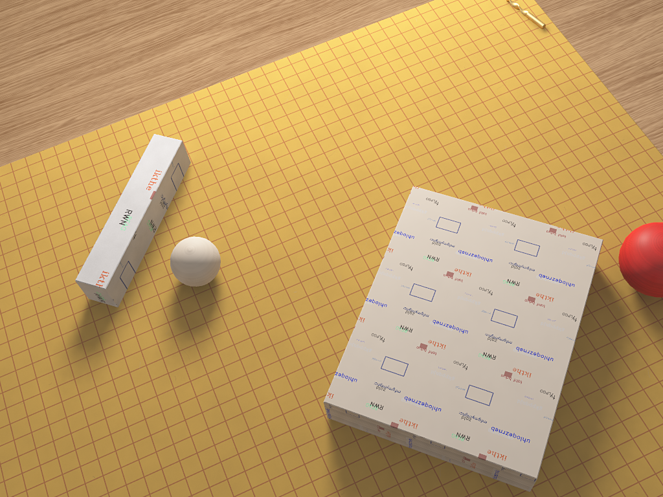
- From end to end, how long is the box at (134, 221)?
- 20.6 centimeters
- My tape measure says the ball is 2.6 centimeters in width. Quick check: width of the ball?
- 2.6 centimeters
